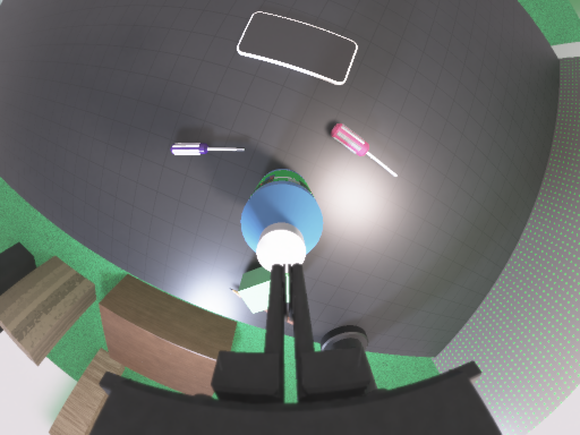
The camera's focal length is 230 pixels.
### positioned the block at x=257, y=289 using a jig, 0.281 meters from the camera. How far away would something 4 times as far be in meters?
1.124m

